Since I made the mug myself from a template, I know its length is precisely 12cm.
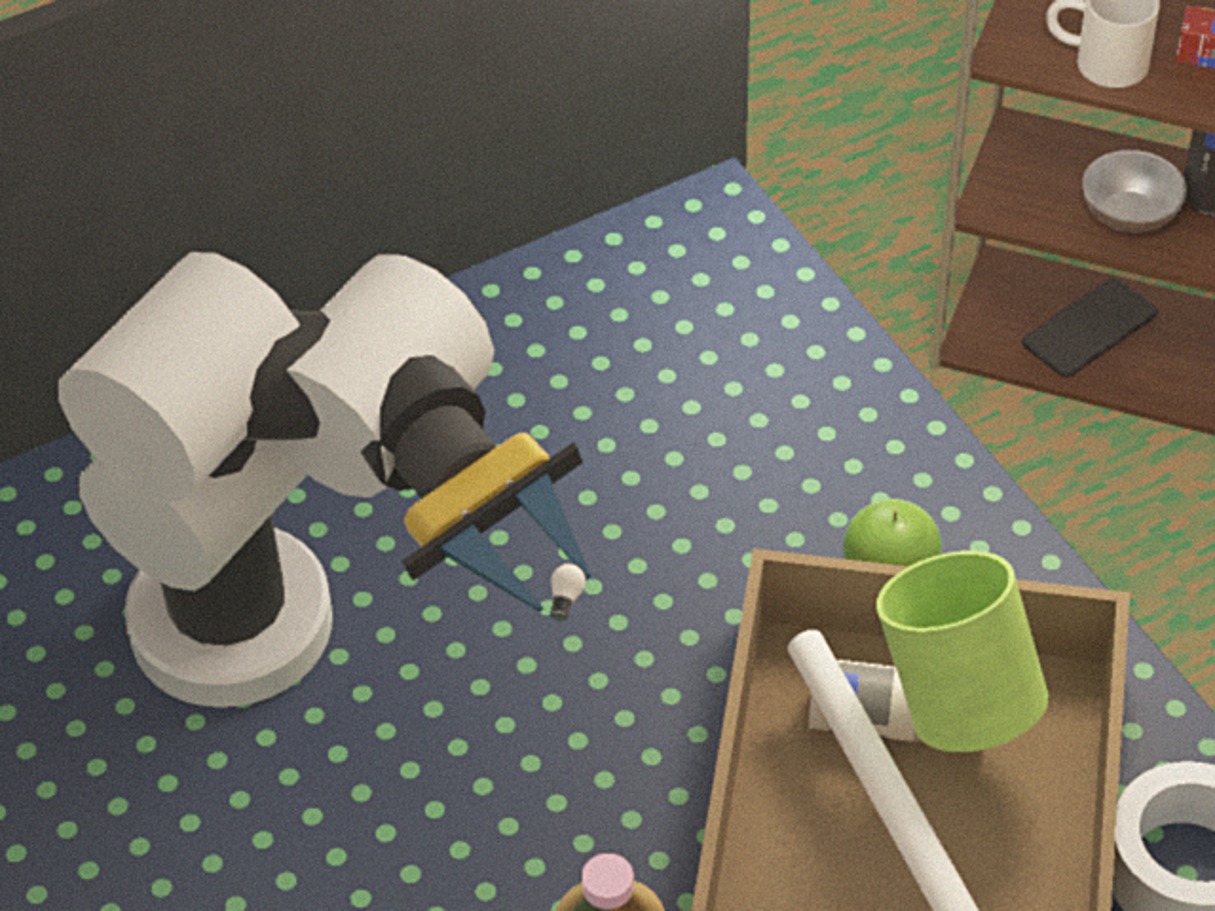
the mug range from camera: 162cm
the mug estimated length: 12cm
